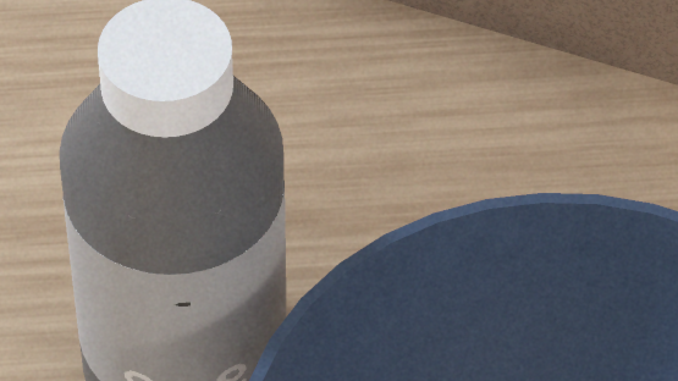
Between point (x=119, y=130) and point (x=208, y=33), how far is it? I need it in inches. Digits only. 1.2
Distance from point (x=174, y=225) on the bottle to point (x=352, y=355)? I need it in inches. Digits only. 2.7
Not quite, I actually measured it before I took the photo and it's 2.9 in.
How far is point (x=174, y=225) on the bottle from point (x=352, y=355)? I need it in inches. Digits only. 2.9
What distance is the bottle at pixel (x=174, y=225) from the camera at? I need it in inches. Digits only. 29
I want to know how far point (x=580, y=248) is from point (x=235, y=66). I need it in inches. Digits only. 5.7
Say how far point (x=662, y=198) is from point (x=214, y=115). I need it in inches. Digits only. 7.2
